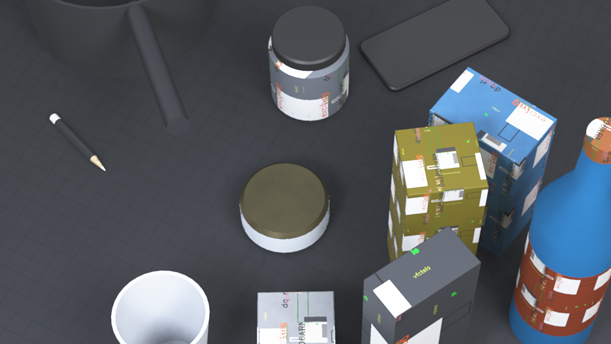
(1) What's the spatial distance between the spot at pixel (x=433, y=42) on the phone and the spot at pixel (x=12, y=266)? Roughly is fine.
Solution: Roughly 48 cm.
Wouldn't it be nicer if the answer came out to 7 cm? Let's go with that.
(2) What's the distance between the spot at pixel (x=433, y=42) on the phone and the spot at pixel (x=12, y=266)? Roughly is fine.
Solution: Around 48 cm, point to point.
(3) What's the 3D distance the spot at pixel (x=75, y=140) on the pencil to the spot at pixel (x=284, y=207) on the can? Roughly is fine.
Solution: Roughly 23 cm in a straight line.
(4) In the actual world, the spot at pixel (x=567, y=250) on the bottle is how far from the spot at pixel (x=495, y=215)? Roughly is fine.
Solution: Around 16 cm.
